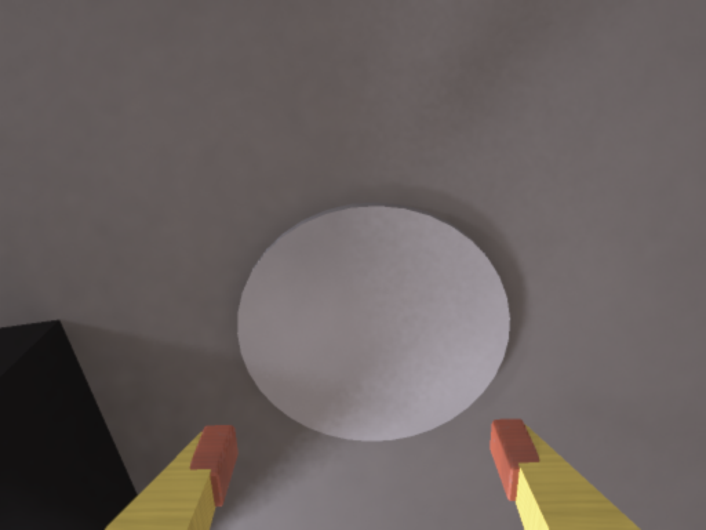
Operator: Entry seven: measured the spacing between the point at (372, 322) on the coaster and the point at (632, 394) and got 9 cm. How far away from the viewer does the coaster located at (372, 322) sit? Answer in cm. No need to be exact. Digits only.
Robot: 15
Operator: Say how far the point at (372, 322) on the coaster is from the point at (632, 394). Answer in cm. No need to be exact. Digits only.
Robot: 9
